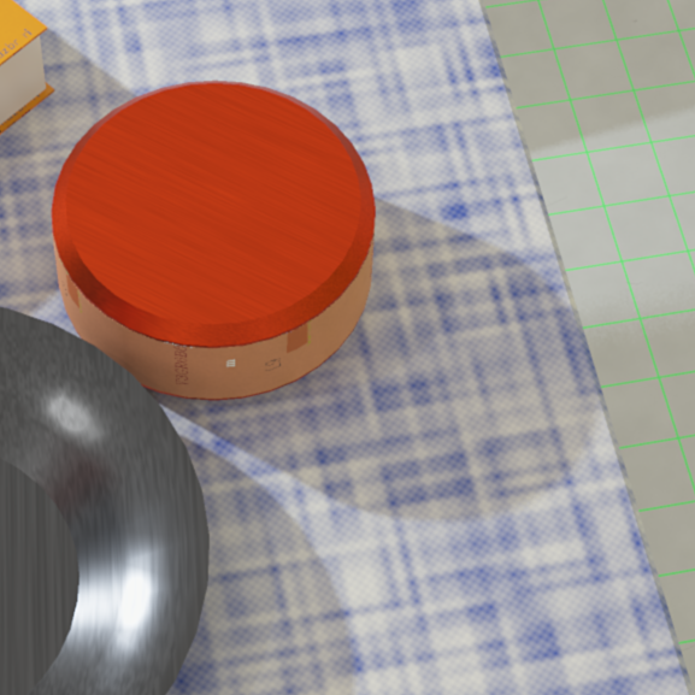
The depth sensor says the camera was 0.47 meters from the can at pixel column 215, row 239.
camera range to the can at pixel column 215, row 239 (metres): 0.47
